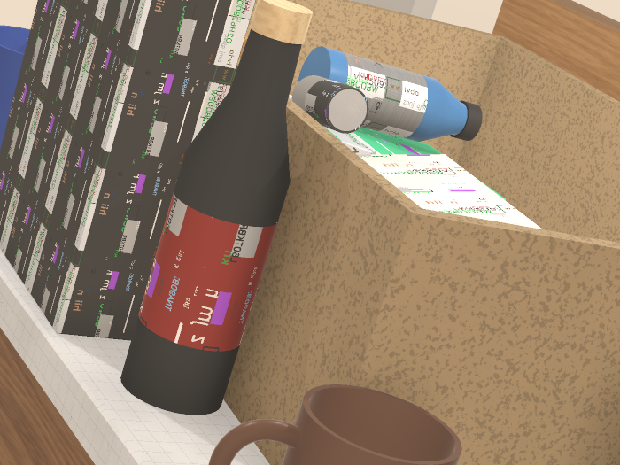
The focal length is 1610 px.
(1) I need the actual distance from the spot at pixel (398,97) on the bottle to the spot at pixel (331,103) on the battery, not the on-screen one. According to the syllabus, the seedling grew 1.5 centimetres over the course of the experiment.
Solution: 11.5 centimetres.
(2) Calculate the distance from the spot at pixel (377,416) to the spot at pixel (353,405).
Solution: 1.4 centimetres.
